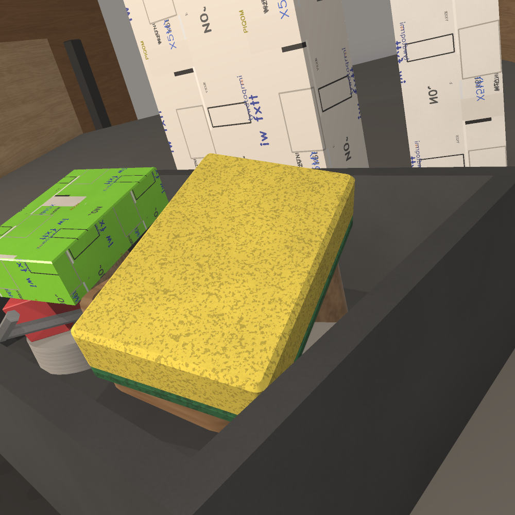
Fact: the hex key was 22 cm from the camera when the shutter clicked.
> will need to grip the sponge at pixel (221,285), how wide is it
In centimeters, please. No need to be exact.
6 cm
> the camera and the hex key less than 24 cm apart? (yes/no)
Yes
